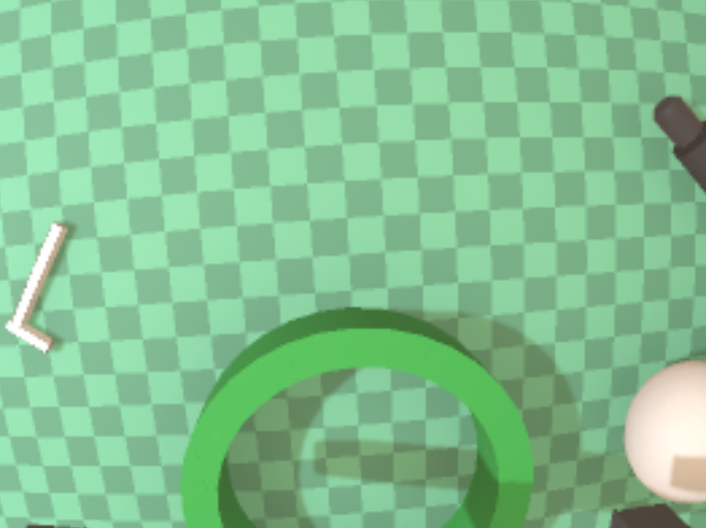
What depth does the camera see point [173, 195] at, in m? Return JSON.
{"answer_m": 0.166}
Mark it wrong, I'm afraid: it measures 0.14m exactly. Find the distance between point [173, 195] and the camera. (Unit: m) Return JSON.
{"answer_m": 0.14}
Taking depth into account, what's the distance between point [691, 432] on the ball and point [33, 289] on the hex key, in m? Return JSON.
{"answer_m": 0.158}
